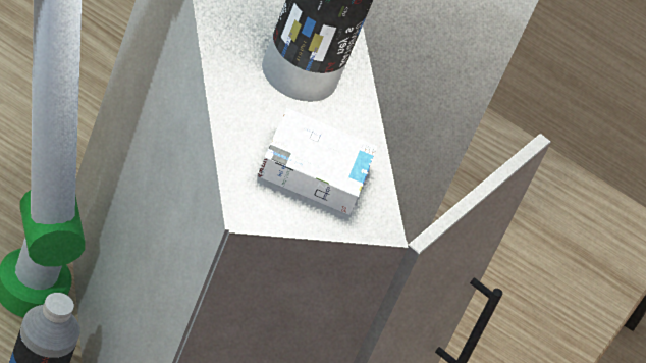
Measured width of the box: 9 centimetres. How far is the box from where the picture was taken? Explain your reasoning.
Actual size = 9.0 cm (given)
Edges: (271, 141), (363, 180)
Size in the image = √((363 − 271)² + (180 − 141)²) = 100 px
Focal length ≈ 2630 px
Depth = focal length × actual size / size in the image = 2630 × 9.0 / 100 = 236.7 cm
